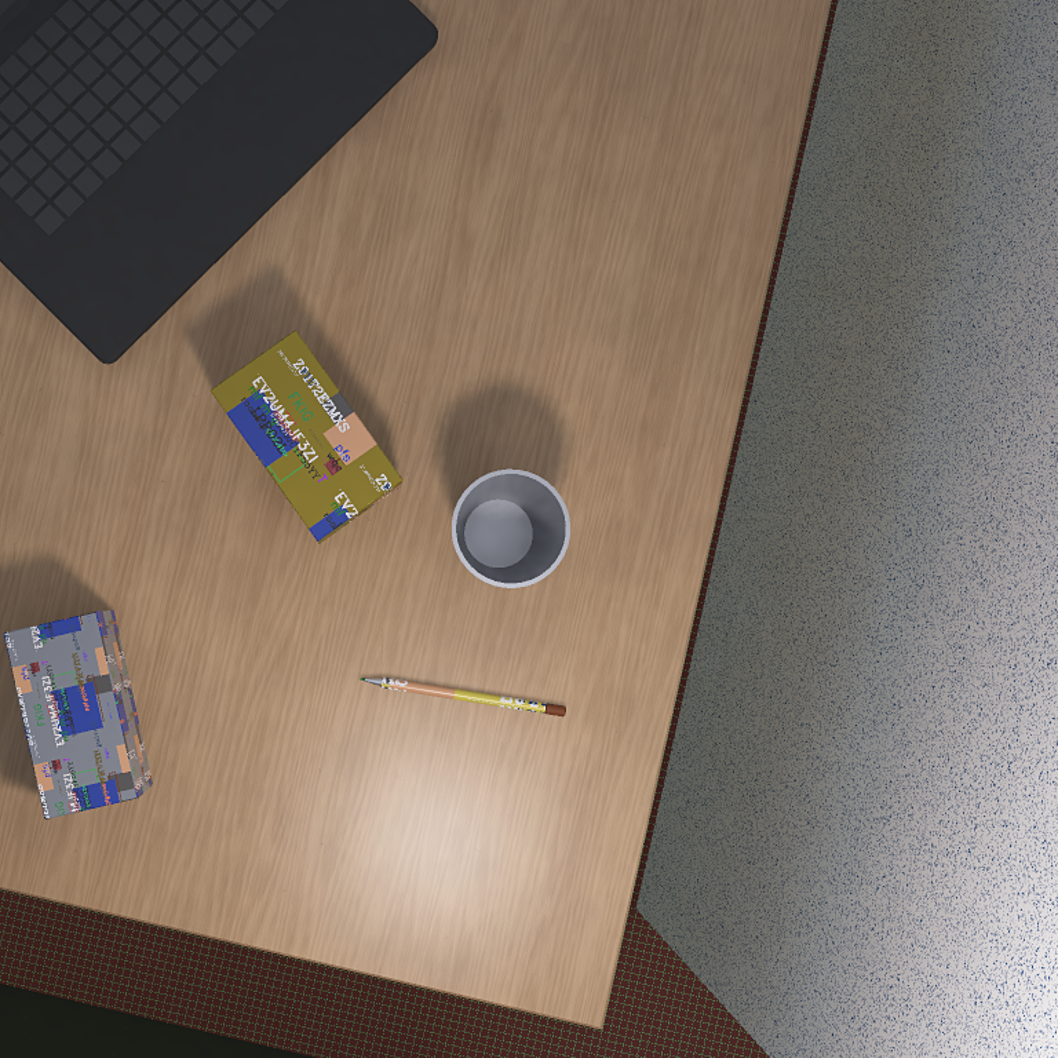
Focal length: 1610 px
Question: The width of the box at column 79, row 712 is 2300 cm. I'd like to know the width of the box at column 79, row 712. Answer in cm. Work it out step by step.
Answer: 2300 cm can't be right, so I'll go by the picture.
Depth: about 108.1 cm
Edges: (23, 726), (134, 701)
Span in pixels = sqrt((134 - 23)^2 + (726 - 701)^2) = 114 px
Physical span = depth * span in pixels / focal length = 108.1 * 114 / 1610 = 7.7 cm
